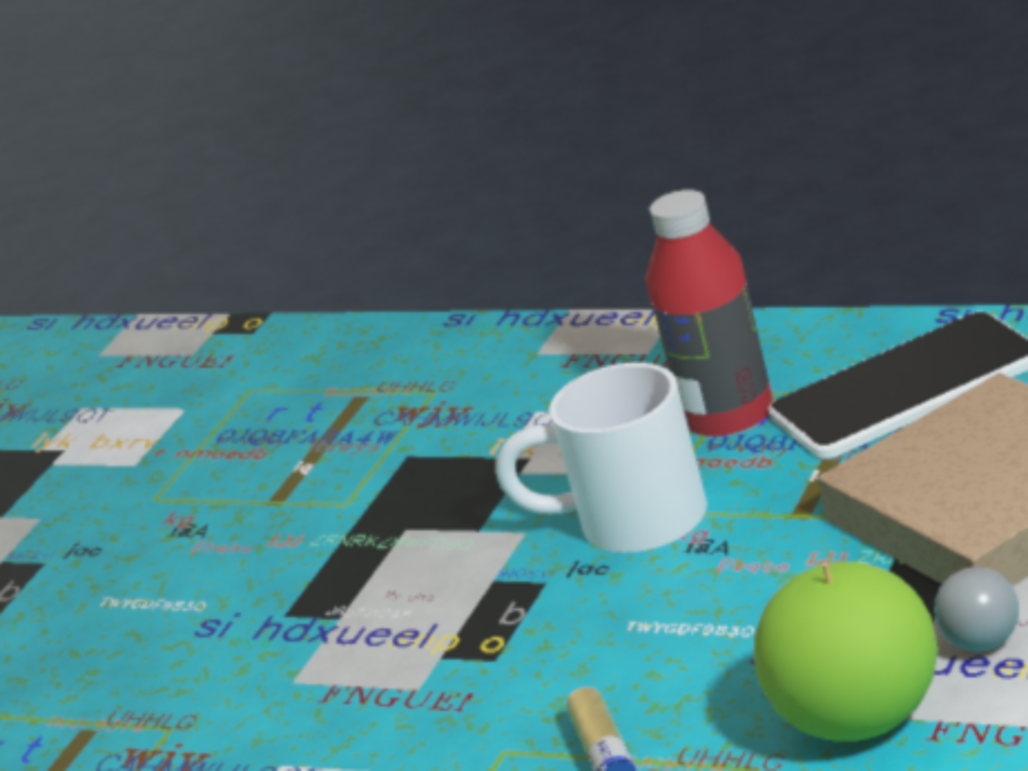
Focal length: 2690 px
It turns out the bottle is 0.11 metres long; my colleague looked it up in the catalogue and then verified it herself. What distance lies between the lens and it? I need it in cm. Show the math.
Physical size = 11.0 cm (from the question)
Edges: (674, 192), (734, 432)
Size in pixels = sqrt((734 - 674)^2 + (432 - 192)^2) = 247 px
Distance from the camera = focal length * physical size / size in pixels = 2690 * 11.0 / 247 = 119.8 cm
